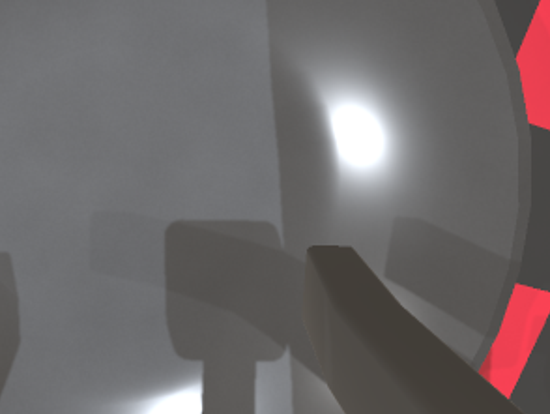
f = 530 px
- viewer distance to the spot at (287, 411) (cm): 16
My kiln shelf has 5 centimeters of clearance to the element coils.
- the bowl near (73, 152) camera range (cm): 13
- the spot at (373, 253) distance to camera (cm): 15
